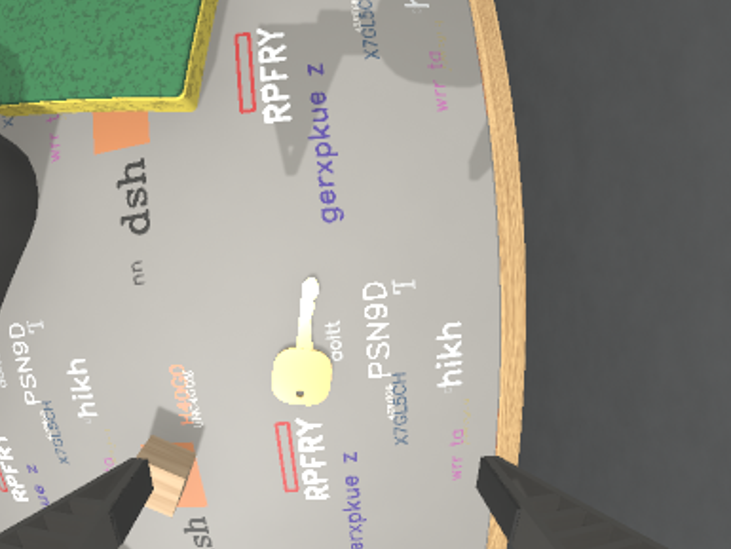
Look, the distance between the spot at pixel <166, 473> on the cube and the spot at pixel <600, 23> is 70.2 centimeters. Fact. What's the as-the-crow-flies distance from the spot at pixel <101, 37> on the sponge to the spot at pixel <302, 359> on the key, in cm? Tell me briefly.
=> 17.5 centimeters
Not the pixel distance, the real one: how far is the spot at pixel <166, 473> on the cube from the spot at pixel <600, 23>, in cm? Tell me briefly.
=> From what you told me, 70.2 centimeters.
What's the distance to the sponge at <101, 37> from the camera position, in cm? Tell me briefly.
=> The camera is 14.9 centimeters from the sponge at <101, 37>.
